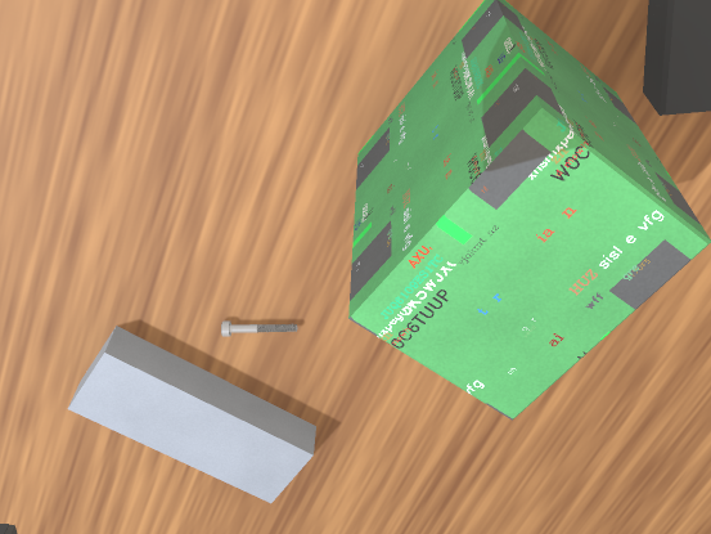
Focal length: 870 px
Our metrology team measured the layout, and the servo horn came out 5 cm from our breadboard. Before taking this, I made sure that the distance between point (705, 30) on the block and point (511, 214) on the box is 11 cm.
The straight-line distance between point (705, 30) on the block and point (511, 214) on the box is 11 cm.
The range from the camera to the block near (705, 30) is 27 cm.
